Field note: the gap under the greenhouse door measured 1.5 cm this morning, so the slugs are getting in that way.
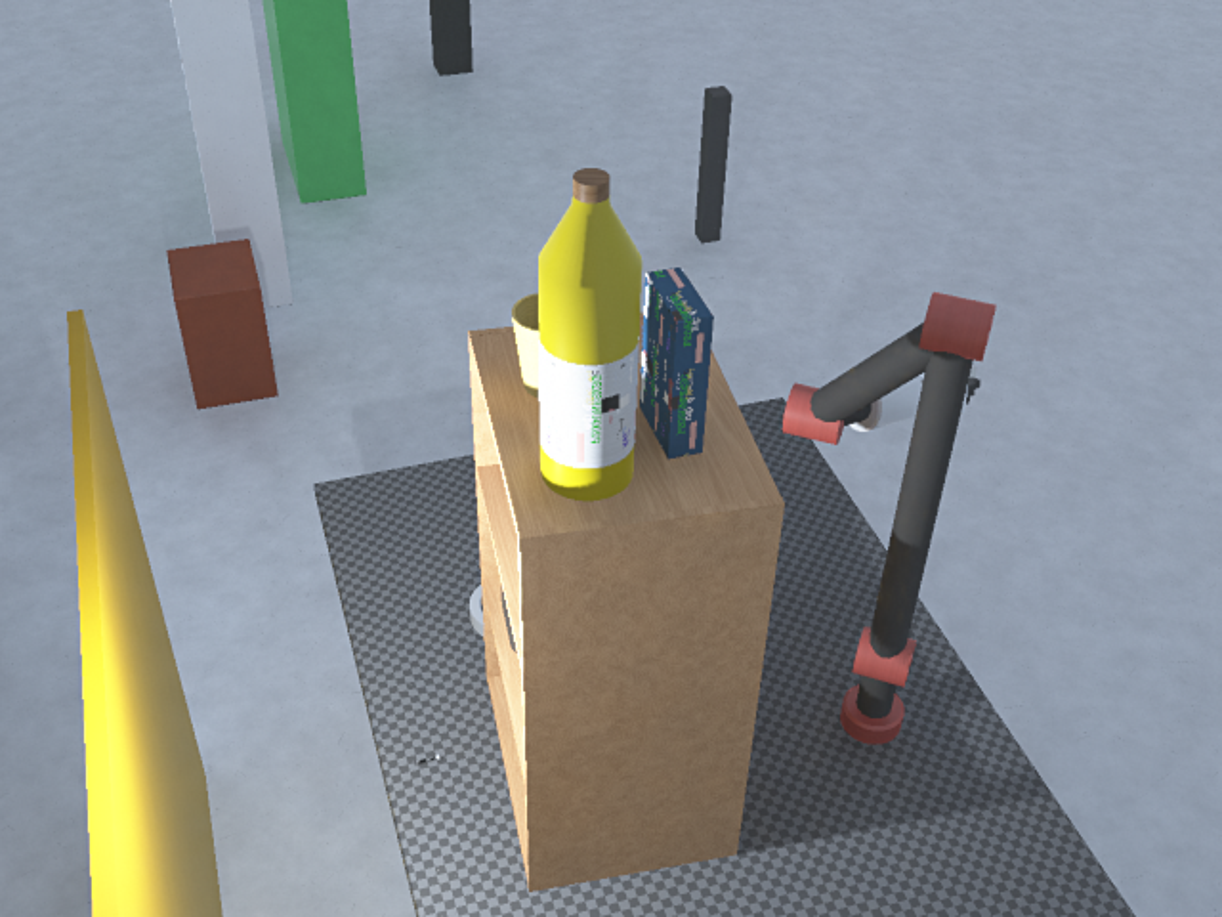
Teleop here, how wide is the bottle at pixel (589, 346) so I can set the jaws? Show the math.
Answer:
Depth ≈ 119.3 cm
Edge pixels: (539, 334), (638, 334)
Size in pixels = 638 - 539 = 99 px
Focal length ≈ 1390 px
Physical size = depth * size in pixels / focal length = 119.3 * 99 / 1390 = 8.5 cm
